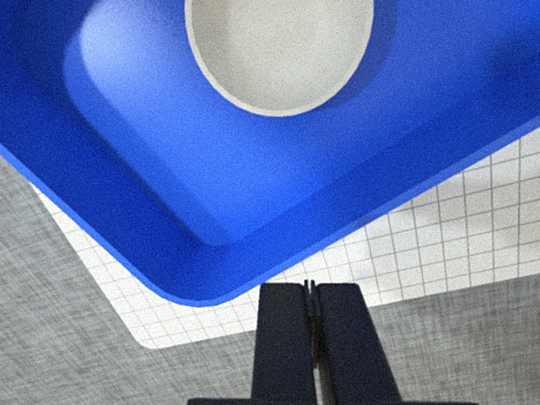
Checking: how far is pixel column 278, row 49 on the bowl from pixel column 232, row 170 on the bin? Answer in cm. ~7.7 centimeters.
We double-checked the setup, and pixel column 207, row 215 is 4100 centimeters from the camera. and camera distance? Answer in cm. About 22 centimeters, going by the photo. Is 4100 centimeters a typo?
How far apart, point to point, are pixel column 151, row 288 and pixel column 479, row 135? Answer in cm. ~18.4 centimeters.
